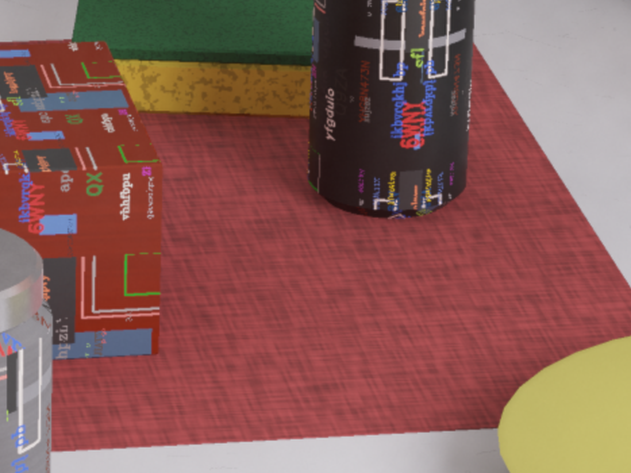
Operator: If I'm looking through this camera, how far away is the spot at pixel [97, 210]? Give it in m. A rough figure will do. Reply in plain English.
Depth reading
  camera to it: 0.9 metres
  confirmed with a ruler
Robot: Depth: 0.9 metres.
